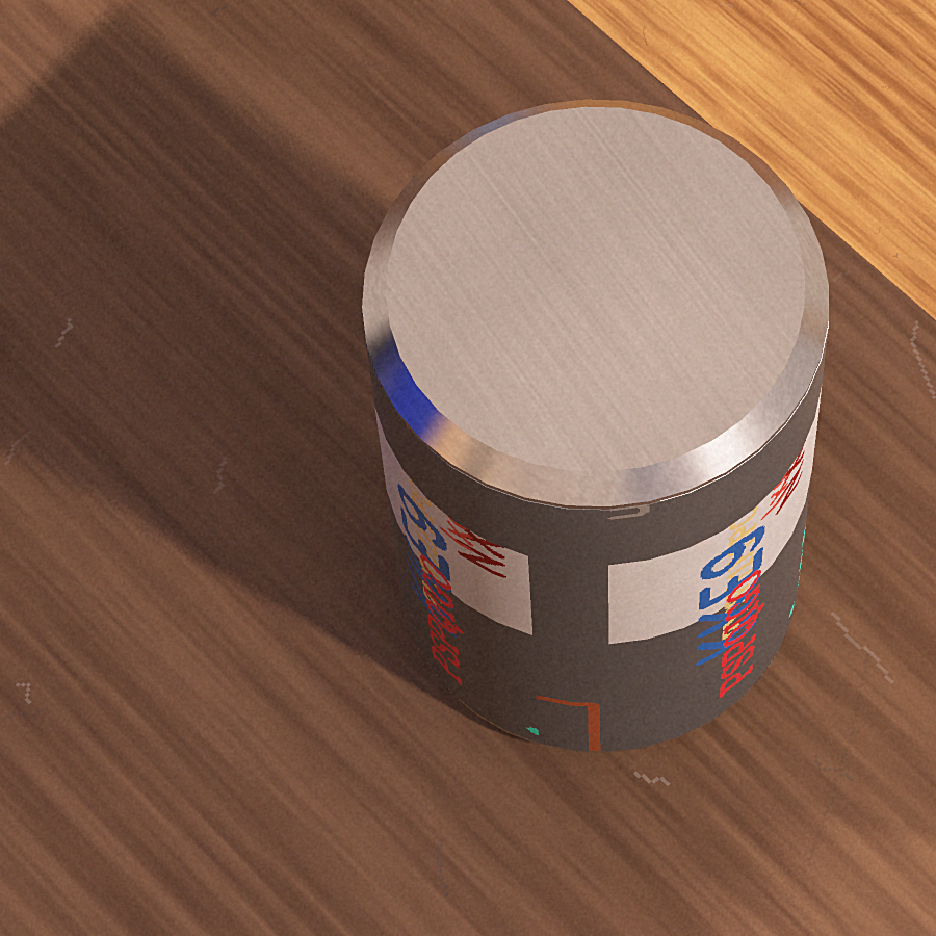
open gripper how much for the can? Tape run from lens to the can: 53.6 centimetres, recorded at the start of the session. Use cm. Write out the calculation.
Depth = 53.6 cm, as given
Edges: (381, 454), (819, 396)
Size in the image = sqrt((819 - 381)**2 + (454 - 396)**2) = 442 px
Focal length ~ 3330 px
Physical size = depth * size in the image / focal length = 53.6 * 442 / 3330 = 7.1 cm
